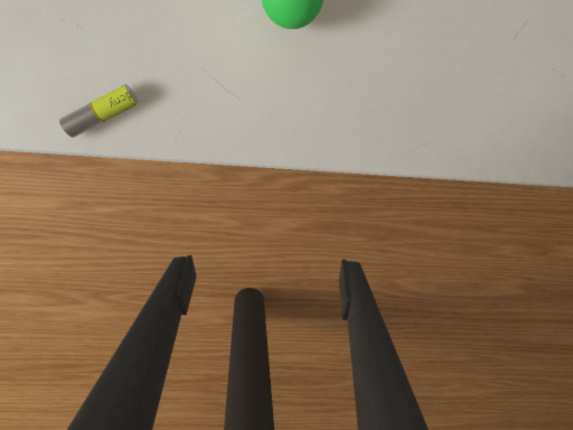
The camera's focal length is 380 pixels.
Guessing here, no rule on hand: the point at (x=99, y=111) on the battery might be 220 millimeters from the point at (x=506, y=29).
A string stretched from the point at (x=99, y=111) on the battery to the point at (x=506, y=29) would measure 290 millimeters.
